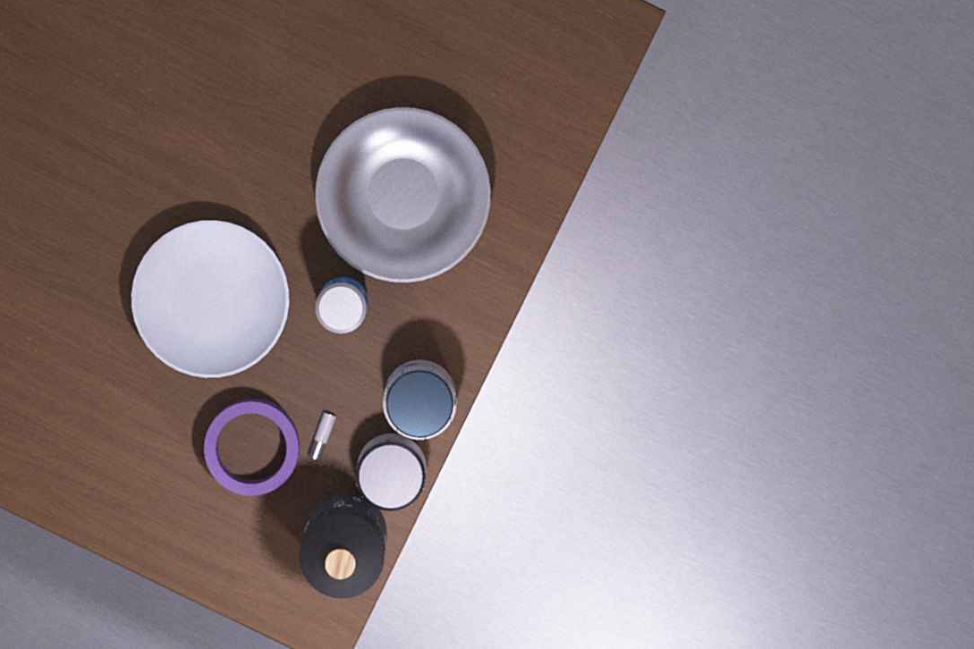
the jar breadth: 0.08 m.
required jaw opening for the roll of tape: 0.1 m.
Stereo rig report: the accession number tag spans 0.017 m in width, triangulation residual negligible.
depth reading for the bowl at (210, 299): 5.08 m.
